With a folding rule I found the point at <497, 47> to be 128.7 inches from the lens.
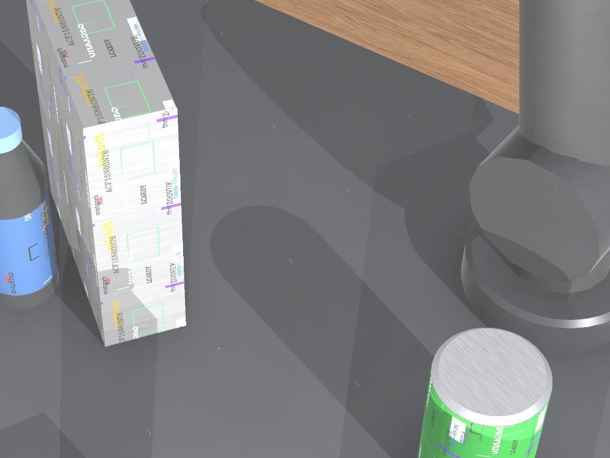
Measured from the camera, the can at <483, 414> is 44.9 inches away.
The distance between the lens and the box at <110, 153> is 46 inches.
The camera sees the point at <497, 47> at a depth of 128.7 inches.
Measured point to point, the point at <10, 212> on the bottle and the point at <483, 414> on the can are 16 inches apart.
